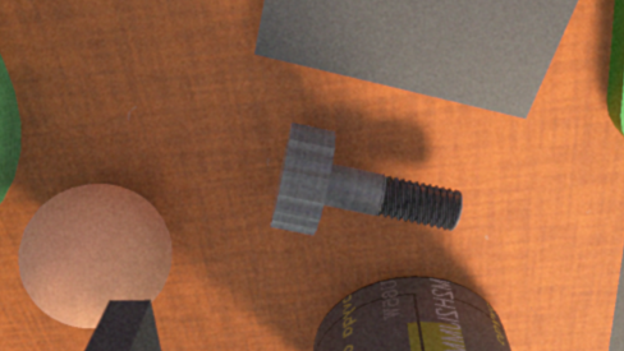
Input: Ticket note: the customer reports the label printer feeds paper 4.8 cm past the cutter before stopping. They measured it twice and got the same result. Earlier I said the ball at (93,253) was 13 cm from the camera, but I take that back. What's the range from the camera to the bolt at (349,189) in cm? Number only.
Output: 17
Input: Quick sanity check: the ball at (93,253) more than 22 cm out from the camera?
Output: nope
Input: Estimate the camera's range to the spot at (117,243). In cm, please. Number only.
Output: 16
